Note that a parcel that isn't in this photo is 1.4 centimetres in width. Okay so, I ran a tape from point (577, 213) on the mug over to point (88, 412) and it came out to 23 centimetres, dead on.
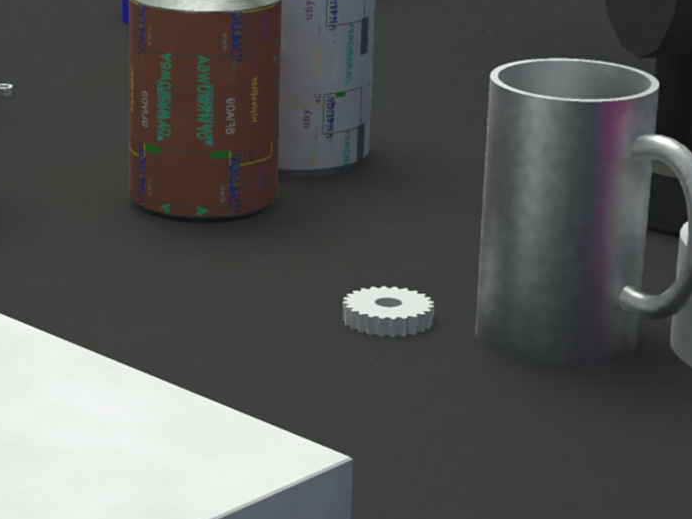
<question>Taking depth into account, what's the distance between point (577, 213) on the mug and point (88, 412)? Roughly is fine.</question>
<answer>23 centimetres</answer>
